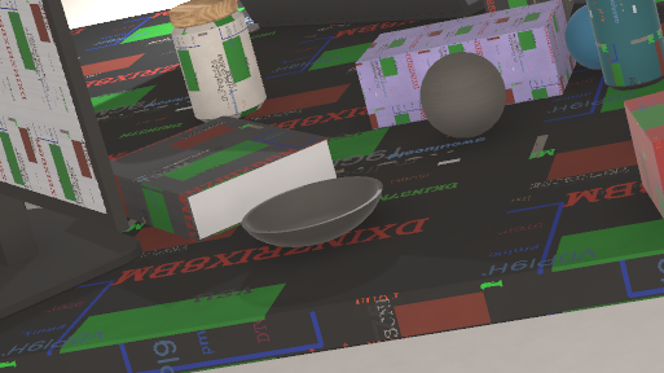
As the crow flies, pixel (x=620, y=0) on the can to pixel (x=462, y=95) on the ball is 0.15 m.
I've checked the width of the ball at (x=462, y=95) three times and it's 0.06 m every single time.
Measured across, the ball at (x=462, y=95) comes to 0.06 m.
